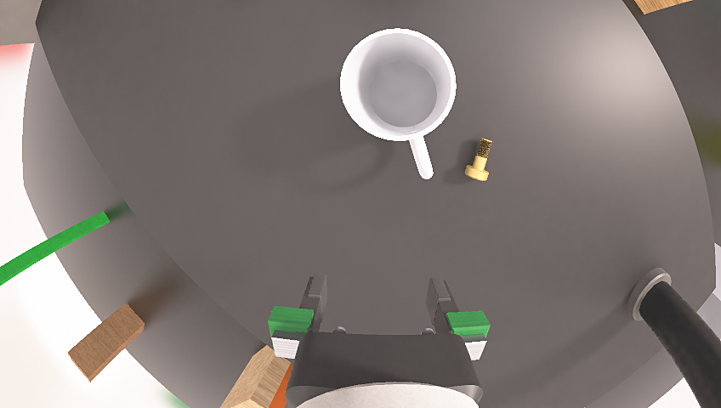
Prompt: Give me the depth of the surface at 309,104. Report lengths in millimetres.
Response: Approximately 269 millimetres

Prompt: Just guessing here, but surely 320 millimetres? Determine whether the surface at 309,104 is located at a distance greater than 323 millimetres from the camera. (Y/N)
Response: N

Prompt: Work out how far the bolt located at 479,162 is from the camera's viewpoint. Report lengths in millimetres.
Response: Approximately 240 millimetres

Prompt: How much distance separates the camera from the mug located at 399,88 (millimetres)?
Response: Approximately 245 millimetres

